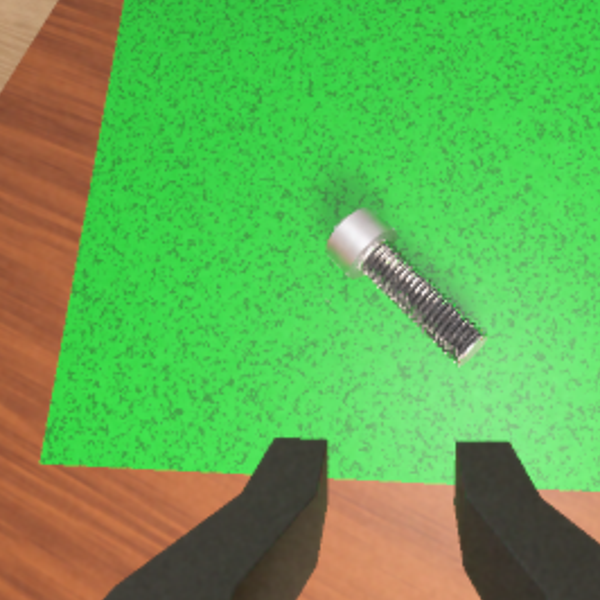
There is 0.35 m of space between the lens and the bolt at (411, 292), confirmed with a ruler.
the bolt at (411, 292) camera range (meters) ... 0.35
